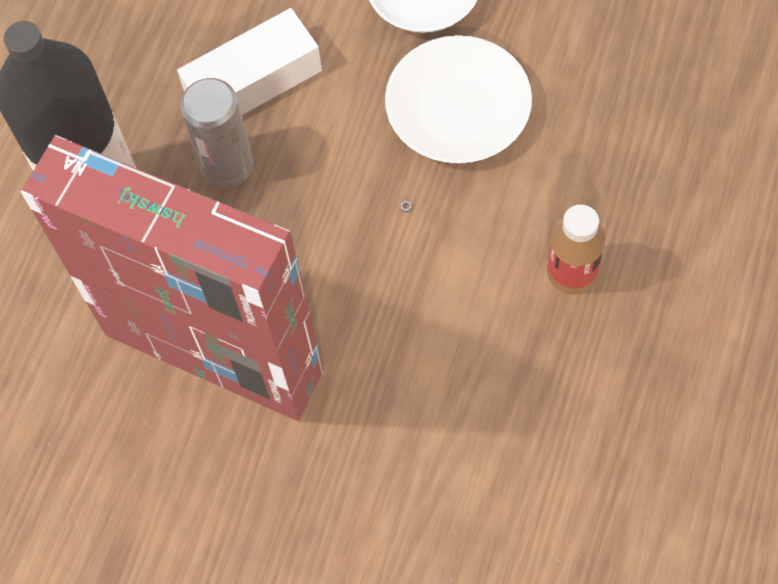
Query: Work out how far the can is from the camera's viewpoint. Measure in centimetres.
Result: 138.1 centimeters
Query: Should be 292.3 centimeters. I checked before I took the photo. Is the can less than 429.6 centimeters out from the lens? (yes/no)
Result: yes
